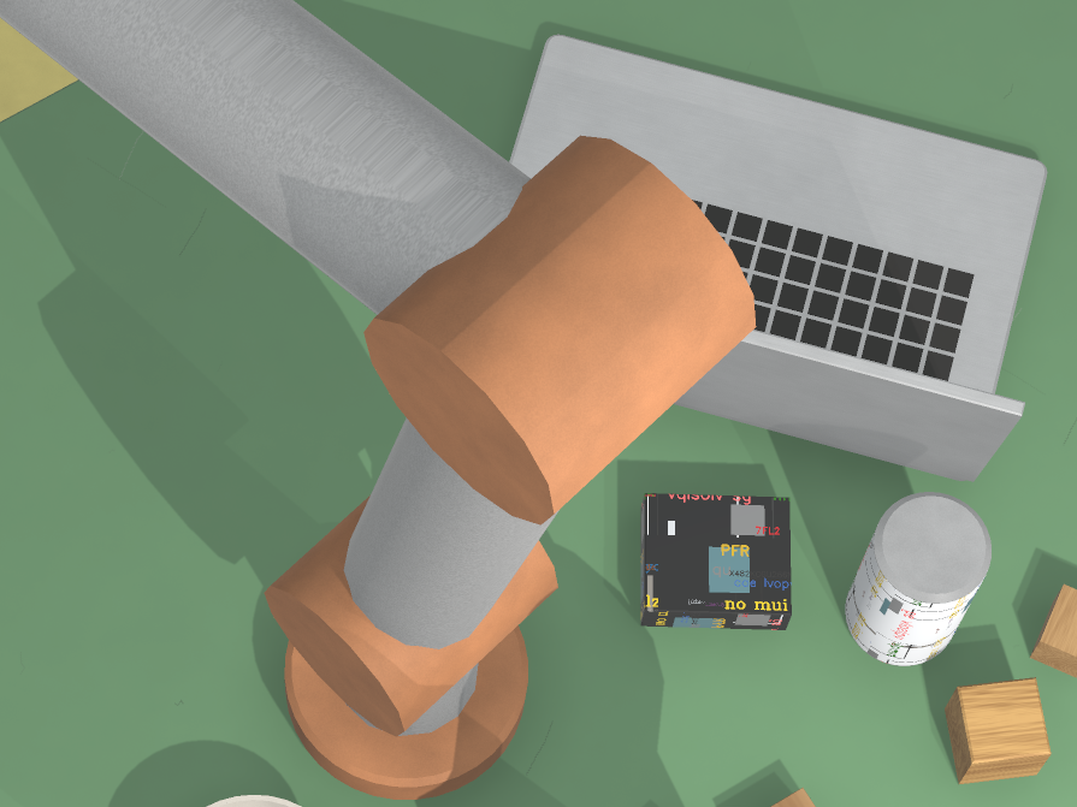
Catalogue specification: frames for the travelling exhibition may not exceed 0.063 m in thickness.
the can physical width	0.06 m
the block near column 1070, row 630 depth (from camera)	1.95 m
